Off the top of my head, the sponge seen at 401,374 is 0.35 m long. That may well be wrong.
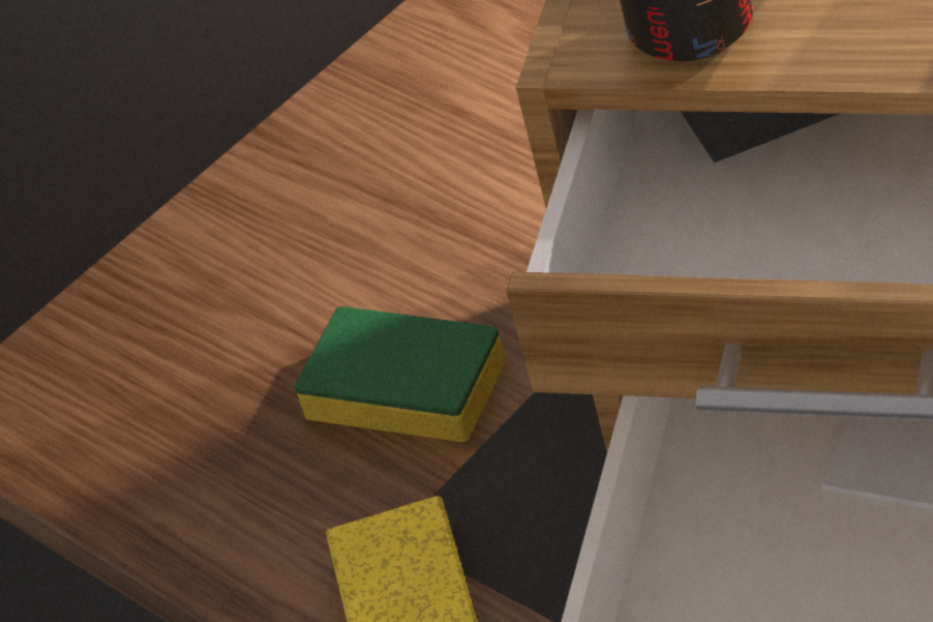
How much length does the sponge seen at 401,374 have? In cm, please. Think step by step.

Distance from the camera ≈ 174.4 cm
Endpoints: (309, 360), (493, 386)
Span in pixels = √((493 − 309)² + (386 − 360)²) = 186 px
Focal length ≈ 2990 px
Physical span = distance from the camera × span in pixels ÷ focal length = 174.4 × 186 ÷ 2990 = 10.8 cm
